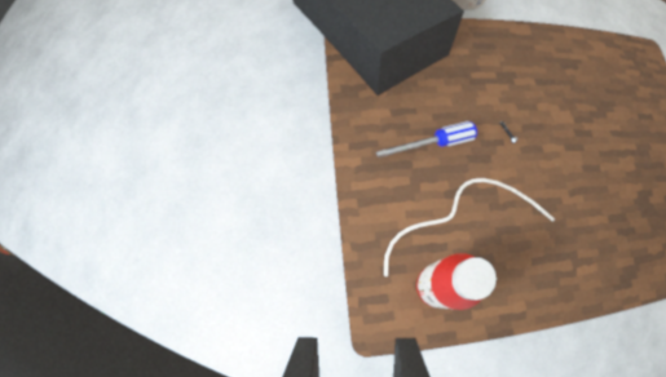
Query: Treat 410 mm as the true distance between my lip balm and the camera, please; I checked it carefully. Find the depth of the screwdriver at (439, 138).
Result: about 419 mm
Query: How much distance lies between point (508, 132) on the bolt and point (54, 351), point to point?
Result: about 746 mm
